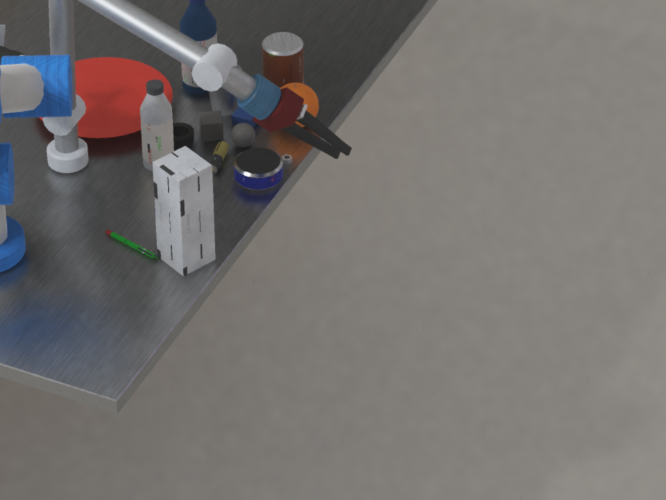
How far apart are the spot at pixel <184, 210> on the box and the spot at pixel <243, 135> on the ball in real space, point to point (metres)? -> Approximately 0.37 metres
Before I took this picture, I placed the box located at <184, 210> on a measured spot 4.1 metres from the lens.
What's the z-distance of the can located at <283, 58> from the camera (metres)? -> Approximately 4.5 metres
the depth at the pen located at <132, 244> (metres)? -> Approximately 4.23 metres
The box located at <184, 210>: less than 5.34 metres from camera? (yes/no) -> Yes
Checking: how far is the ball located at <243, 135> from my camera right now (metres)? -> Approximately 4.43 metres
